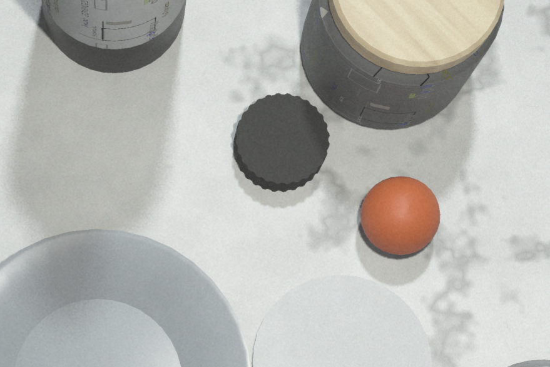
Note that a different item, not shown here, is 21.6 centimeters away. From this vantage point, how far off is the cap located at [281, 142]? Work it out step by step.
Actual size ≈ 4.8 cm
Edges: (239, 121), (322, 163)
Apparent size = √((322 - 239)² + (163 - 121)²) = 93 px
Focal length ≈ 1640 px
Depth = focal length · actual size / apparent size = 1640 · 4.8 / 93 = 84.6 cm
